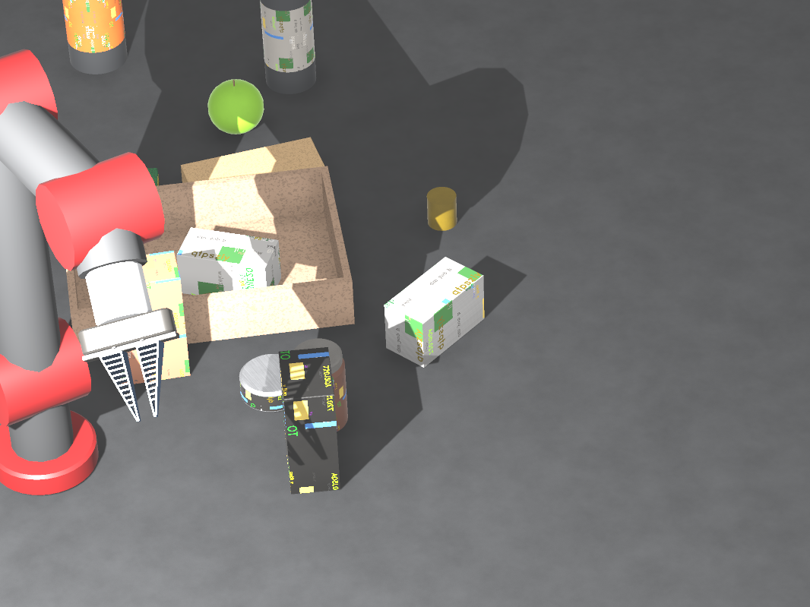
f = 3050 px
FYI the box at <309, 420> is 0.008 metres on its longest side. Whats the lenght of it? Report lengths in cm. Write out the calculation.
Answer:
0.008 metres can't be right, so I'll go by the picture.
Depth: about 387.2 cm
Opposite edges: (304, 349), (315, 492)
Size in pixels = sqrt((315 - 304)^2 + (492 - 349)^2) = 143 px
True size = depth * size in pixels / focal length = 387.2 * 143 / 3050 = 18.2 cm
